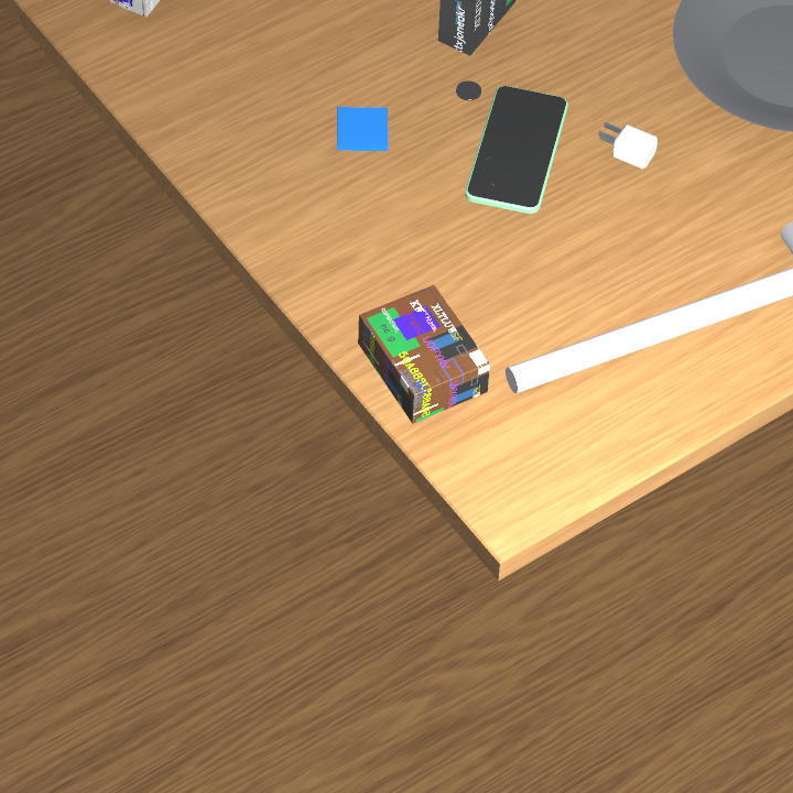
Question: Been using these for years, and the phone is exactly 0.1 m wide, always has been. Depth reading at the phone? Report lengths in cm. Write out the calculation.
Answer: True size ≈ 10.0 cm (from the question)
Edges: (480, 139), (552, 159)
Size in pixels = √((552 − 480)² + (159 − 139)²) = 75 px
Focal length ≈ 3010 px
Distance from the camera = focal length × true size / size in pixels = 3010 × 10.0 / 75 = 401.3 cm
